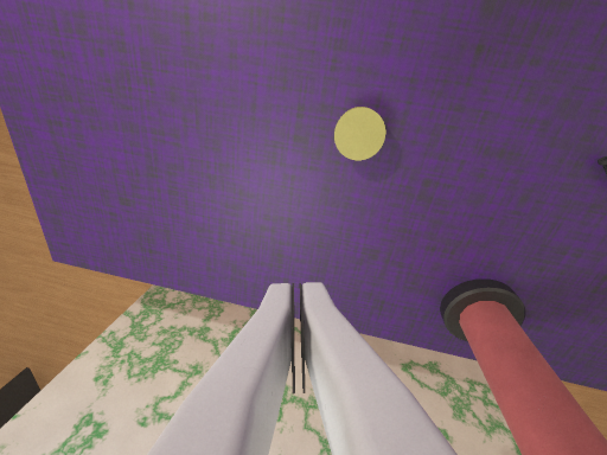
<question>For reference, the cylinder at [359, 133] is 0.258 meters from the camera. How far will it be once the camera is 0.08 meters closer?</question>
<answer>0.178 meters</answer>
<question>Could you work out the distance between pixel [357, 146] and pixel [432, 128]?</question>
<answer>Approximately 0.077 meters</answer>
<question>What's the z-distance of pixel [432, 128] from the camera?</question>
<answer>Approximately 0.268 meters</answer>
